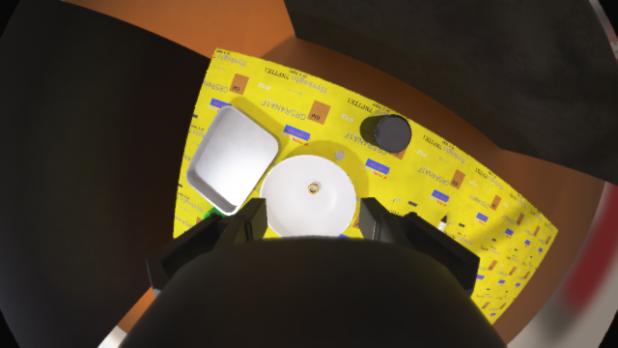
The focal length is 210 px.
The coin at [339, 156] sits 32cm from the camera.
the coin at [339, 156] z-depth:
32cm.
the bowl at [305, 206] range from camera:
34.2cm.
